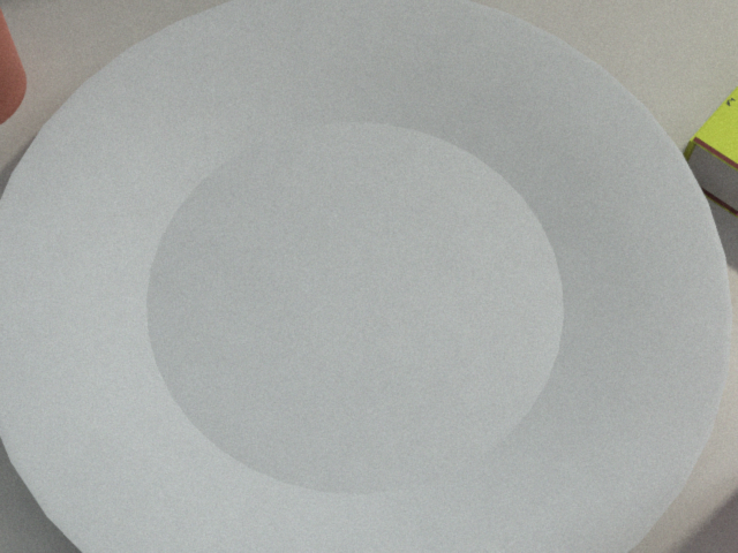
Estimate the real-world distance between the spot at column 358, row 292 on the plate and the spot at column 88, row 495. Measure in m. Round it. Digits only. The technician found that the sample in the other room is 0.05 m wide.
0.11
